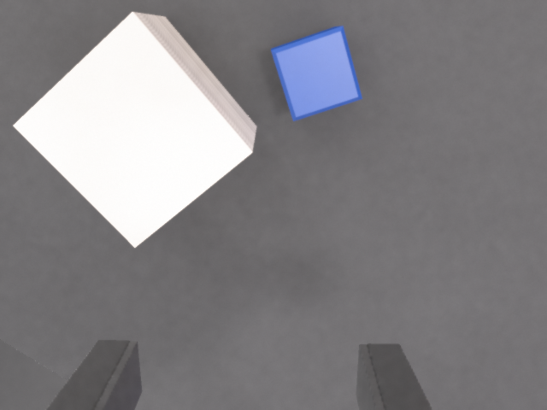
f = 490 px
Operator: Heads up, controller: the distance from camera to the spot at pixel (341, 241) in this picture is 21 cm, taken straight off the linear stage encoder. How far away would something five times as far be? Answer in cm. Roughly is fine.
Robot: 105 cm.
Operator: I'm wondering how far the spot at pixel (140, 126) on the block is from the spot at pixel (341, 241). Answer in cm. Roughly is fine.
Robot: 10 cm.
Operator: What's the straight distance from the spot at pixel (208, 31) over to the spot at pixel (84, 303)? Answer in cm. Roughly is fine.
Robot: 13 cm.
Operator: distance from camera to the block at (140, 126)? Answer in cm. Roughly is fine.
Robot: 15 cm.
